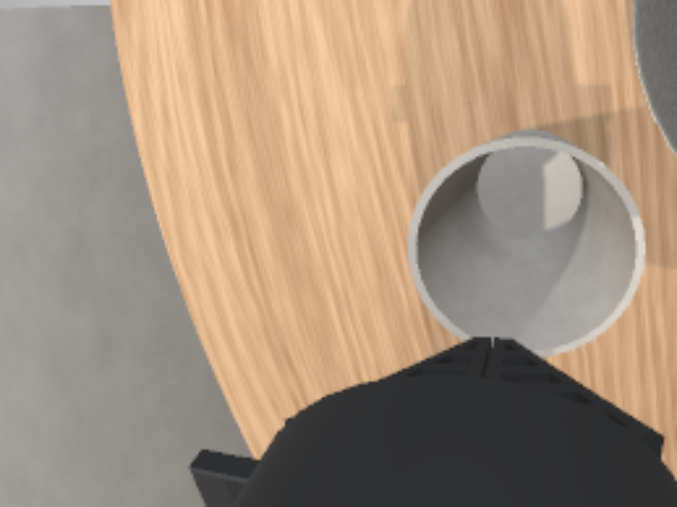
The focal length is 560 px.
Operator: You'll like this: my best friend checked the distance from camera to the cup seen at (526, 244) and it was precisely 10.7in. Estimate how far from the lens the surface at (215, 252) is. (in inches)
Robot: Along the camera's viewing axis, the surface at (215, 252) is 13.8in out.
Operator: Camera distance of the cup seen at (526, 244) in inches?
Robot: The camera sees the cup seen at (526, 244) at a depth of 10.7in.
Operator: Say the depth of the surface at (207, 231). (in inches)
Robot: The range from the camera to the surface at (207, 231) is 13.7in.
